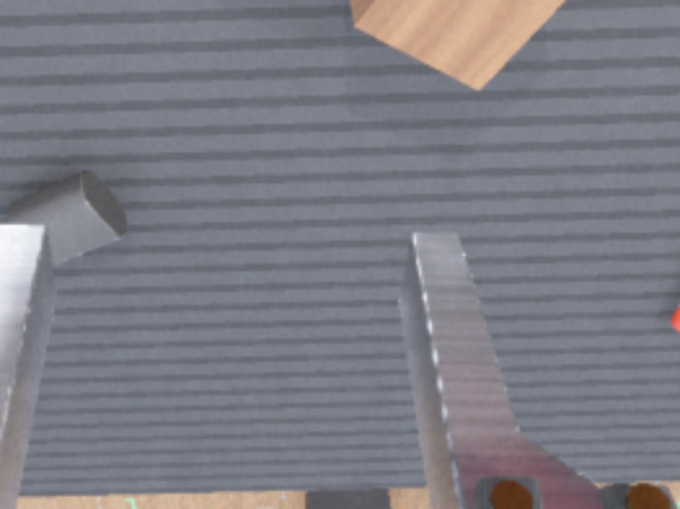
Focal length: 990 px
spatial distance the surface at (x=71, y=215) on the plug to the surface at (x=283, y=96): 89 mm
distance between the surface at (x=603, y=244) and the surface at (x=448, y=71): 156 mm
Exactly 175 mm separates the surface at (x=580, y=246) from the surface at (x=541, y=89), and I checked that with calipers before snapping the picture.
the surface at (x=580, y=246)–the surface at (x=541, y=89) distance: 175 mm
